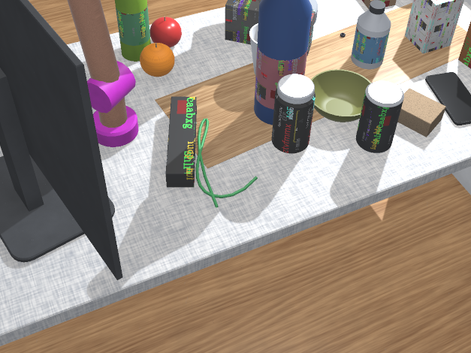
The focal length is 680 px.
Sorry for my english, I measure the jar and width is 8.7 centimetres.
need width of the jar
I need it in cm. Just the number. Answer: 8.7
